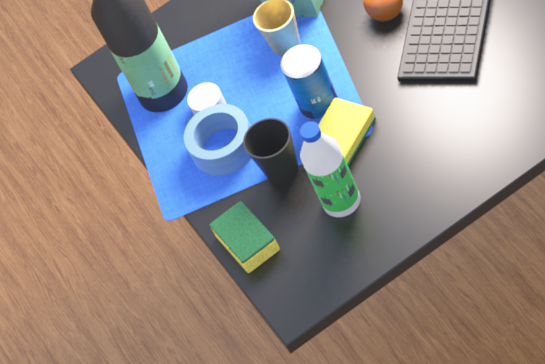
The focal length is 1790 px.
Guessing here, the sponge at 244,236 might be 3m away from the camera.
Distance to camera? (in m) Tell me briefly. I'd estimate 2.79m.
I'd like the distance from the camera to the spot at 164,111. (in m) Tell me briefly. Estimated at 3.02m.
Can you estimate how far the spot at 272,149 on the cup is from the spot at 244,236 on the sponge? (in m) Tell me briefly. Looks like 0.17m.
